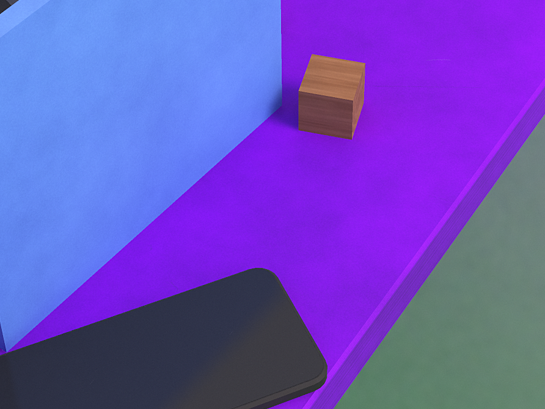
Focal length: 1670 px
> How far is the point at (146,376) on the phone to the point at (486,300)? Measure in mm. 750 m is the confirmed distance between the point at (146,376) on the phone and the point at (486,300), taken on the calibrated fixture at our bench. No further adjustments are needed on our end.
Roughly 746 millimeters. The 750 m figure must have the wrong number or unit.
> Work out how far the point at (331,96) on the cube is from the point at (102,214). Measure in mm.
134 millimeters.
